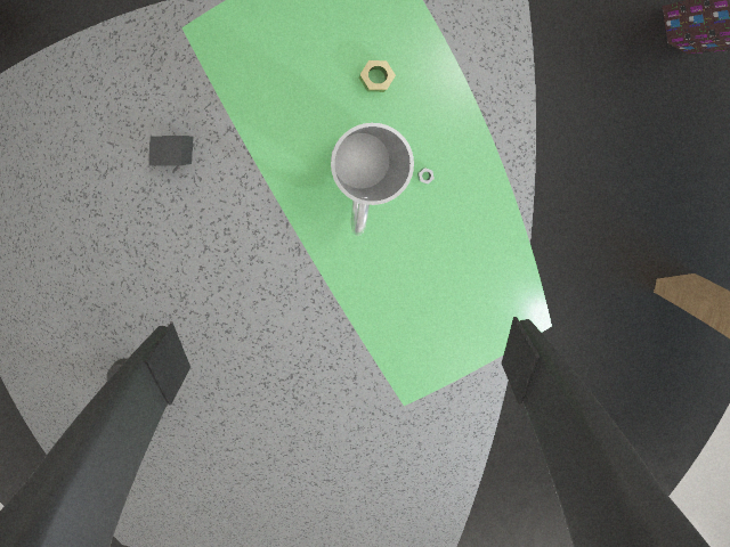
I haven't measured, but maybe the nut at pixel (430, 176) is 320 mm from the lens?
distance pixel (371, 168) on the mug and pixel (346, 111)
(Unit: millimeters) Going straight from pixel (371, 168) on the mug to pixel (346, 111) covers 69 mm.
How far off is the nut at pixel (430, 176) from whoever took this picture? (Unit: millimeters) In camera coordinates, the nut at pixel (430, 176) has a depth of 370 mm.
